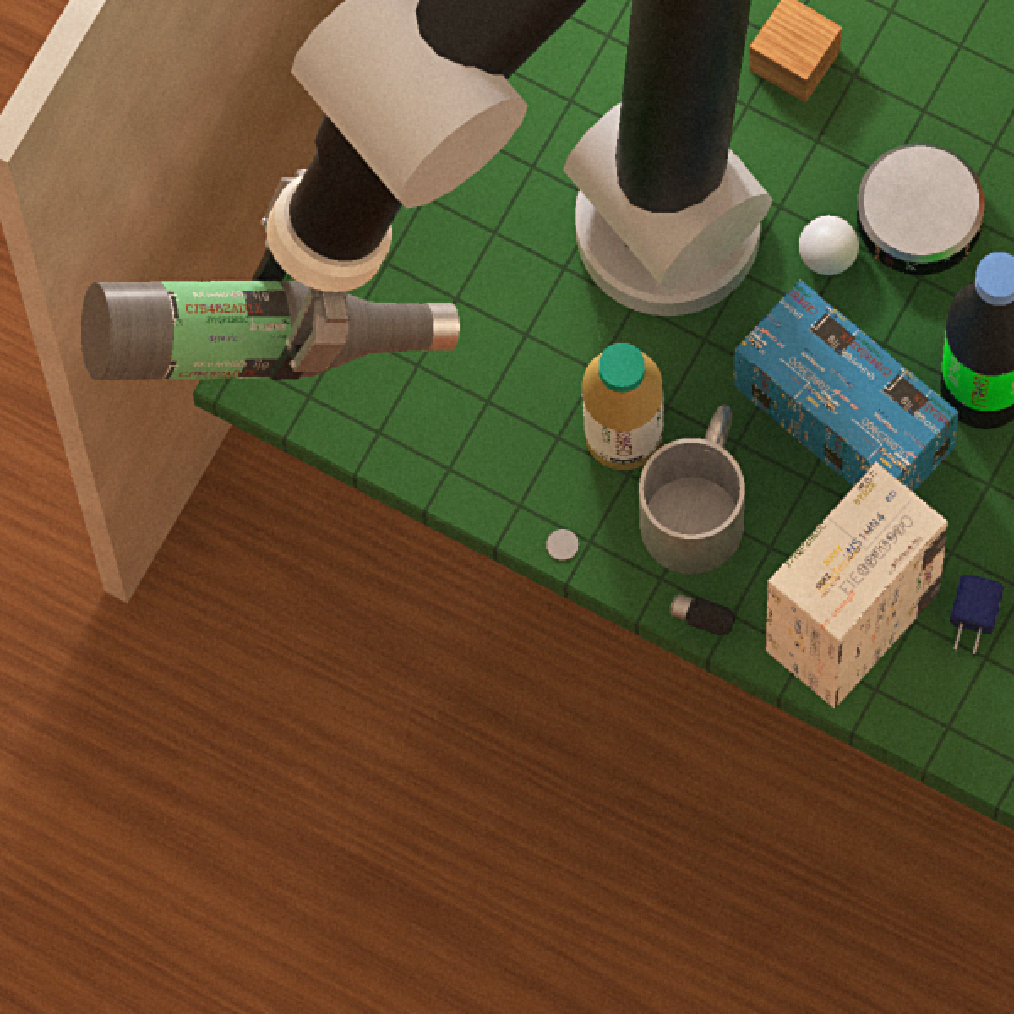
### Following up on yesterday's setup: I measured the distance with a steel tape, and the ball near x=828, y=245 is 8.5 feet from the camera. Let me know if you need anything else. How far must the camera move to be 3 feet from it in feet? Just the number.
5.5

